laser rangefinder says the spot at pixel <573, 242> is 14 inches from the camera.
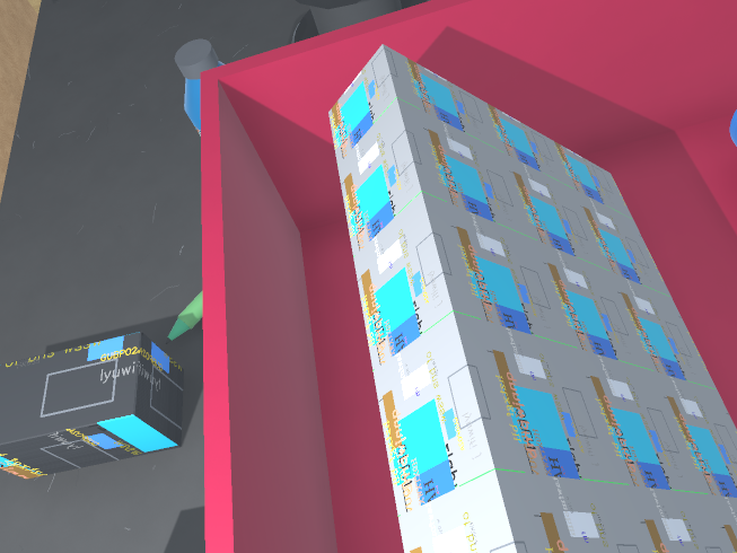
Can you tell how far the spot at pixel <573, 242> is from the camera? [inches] 14 inches
